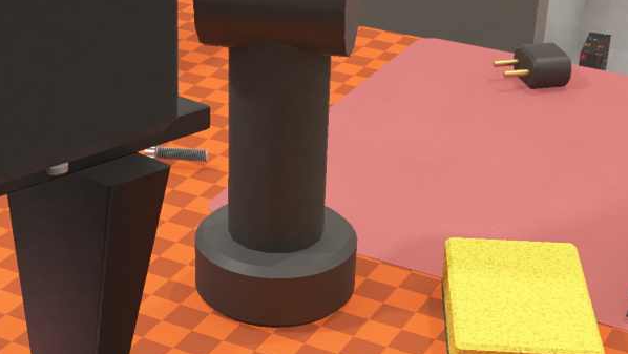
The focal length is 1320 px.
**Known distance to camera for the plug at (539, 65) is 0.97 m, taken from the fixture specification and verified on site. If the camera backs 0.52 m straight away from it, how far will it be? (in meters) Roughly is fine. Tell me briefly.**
That would be 1.49 m.

